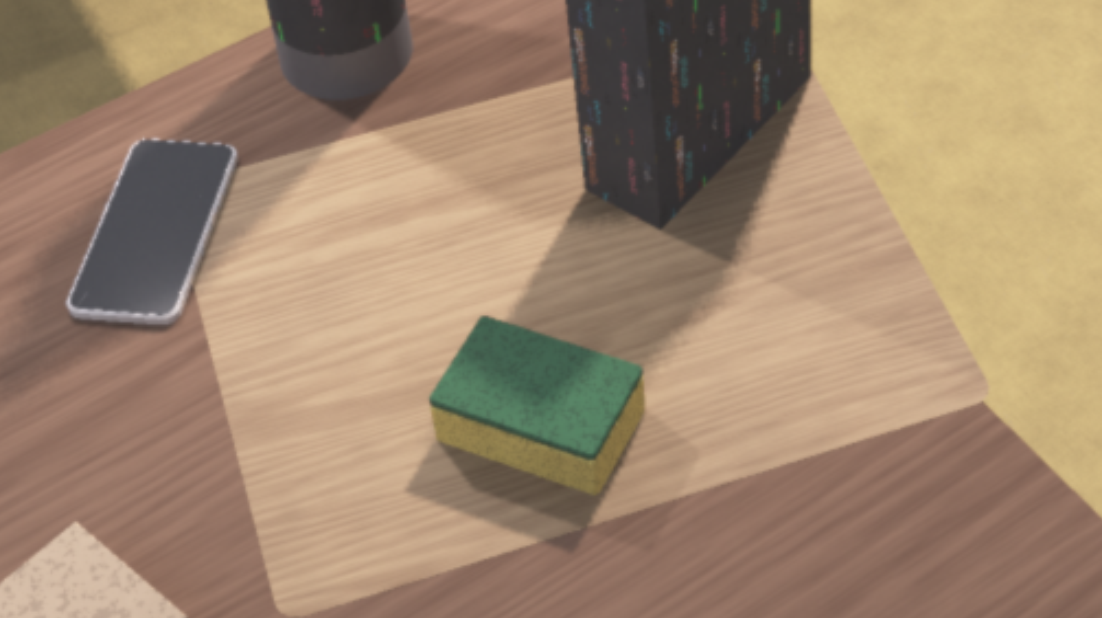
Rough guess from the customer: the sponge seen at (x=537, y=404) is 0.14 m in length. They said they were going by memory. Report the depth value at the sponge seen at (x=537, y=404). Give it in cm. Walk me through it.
True size ≈ 10.8 cm
Endpoints: (445, 371), (630, 435)
Size in pixels = √((630 − 445)² + (435 − 371)²) = 196 px
Focal length ≈ 2340 px
Distance = focal length × true size ÷ size in pixels = 2340 × 10.8 ÷ 196 = 128.9 cm
